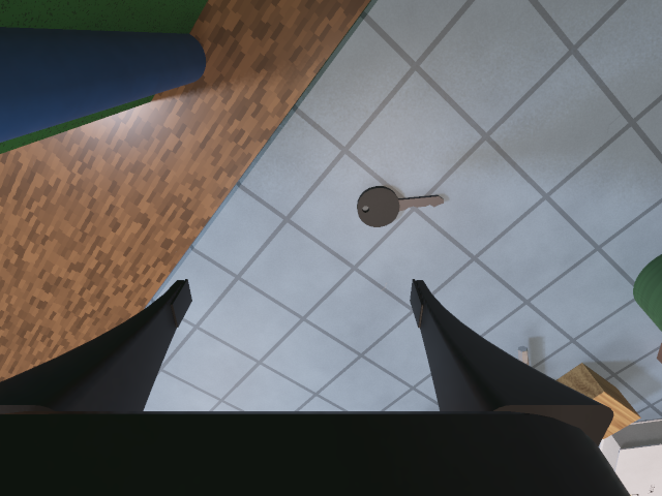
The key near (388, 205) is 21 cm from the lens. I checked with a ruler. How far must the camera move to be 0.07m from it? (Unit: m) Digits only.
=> 0.14
